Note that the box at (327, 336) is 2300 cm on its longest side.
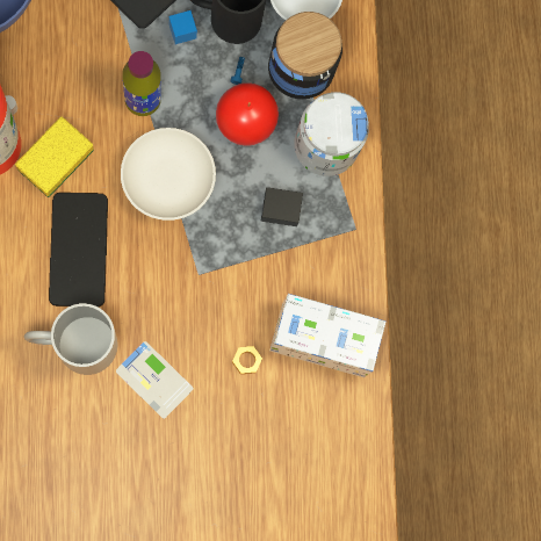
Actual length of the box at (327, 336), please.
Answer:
That 2300 cm doesn't fit this picture. I'd estimate 12 cm.
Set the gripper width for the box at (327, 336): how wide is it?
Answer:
8 cm
